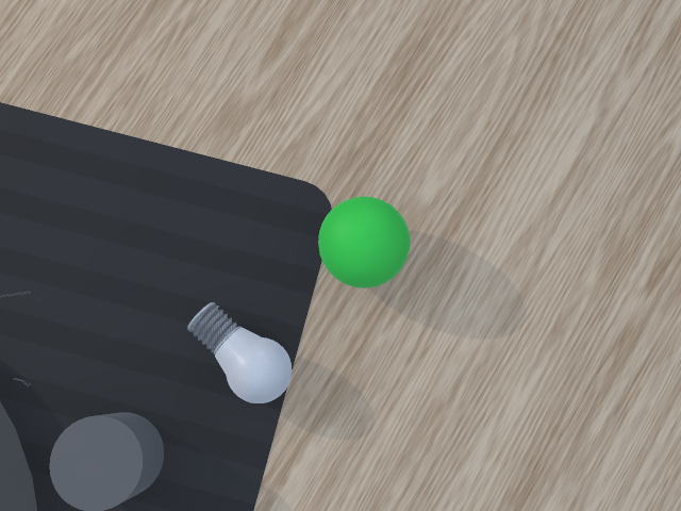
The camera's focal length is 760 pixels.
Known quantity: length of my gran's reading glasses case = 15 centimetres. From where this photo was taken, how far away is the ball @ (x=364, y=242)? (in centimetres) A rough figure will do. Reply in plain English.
The z-distance from the camera to the ball @ (x=364, y=242) is 31 centimetres.

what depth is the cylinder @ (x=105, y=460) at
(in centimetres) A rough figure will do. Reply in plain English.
The scene depth at the cylinder @ (x=105, y=460) is 30 centimetres.

